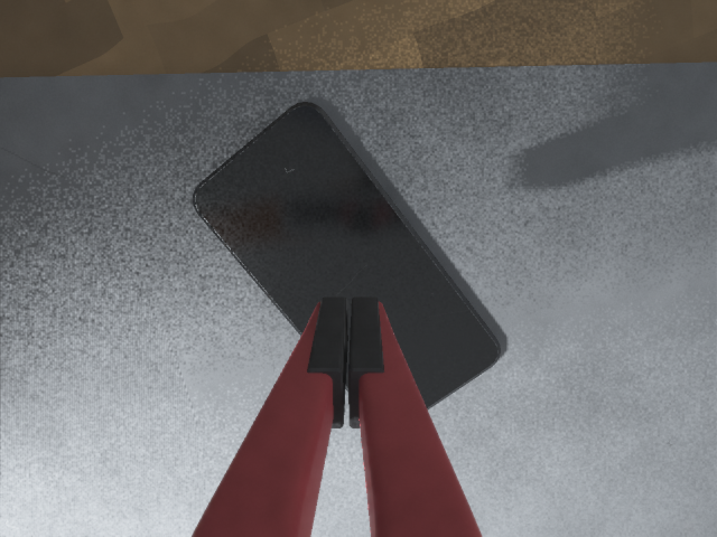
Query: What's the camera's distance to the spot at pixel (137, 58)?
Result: 224 mm
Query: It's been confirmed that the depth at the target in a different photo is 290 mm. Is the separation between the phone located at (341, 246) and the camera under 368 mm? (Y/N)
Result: Y
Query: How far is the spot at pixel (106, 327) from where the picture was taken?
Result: 253 mm
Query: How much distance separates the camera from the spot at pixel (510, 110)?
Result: 224 mm
